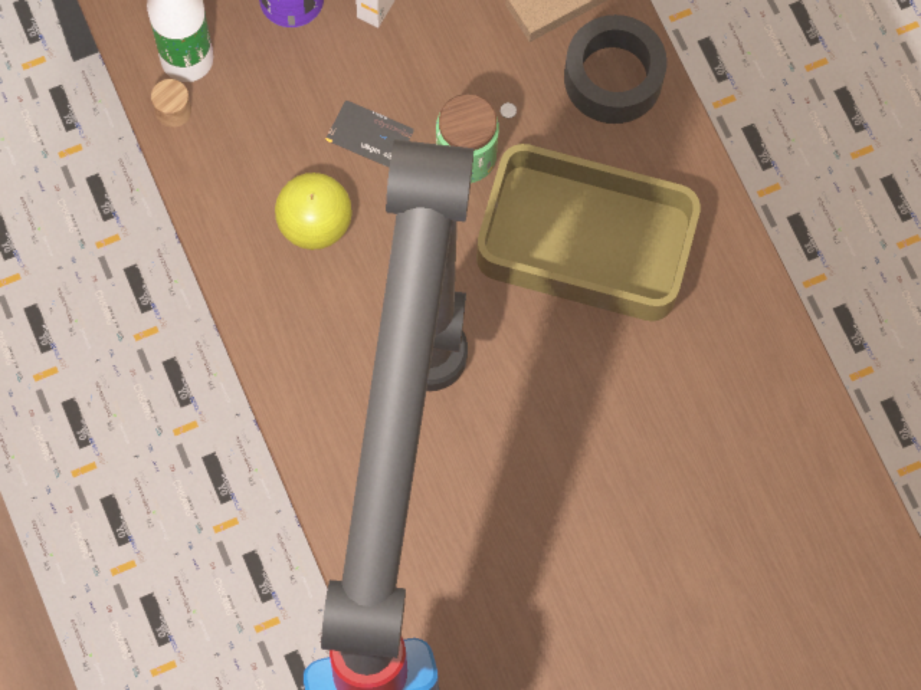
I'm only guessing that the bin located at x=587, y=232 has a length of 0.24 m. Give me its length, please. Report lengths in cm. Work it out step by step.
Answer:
Depth: about 253.1 cm
Edges: (488, 205), (686, 259)
Size in pixels = sqrt((686 - 488)^2 + (259 - 205)^2) = 205 px
Focal length: about 2330 px
True size = depth * size in pixels / focal length = 253.1 * 205 / 2330 = 22.3 cm
